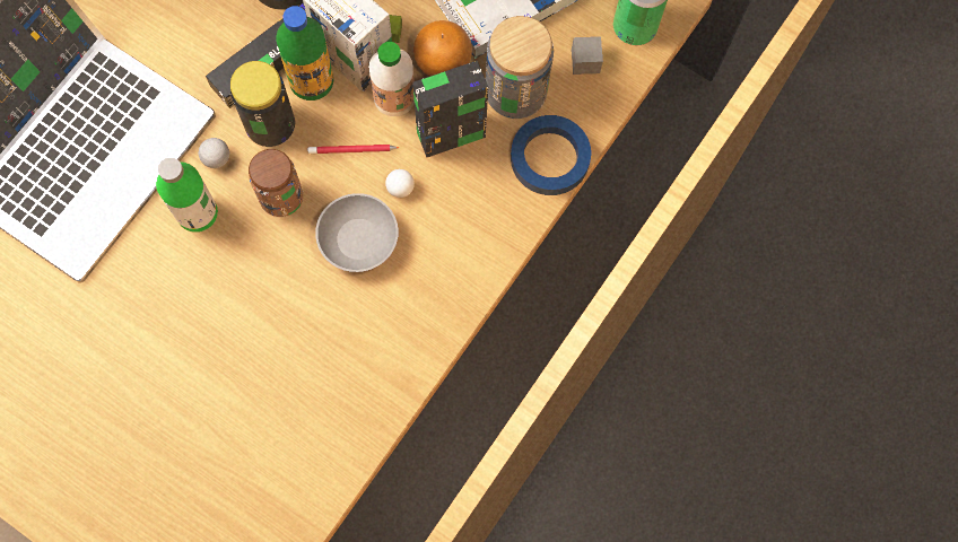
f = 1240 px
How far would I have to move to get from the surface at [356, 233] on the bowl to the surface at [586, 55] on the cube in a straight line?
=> About 1.4 feet apart.
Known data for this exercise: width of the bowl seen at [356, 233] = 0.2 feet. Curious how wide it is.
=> 0.2 feet
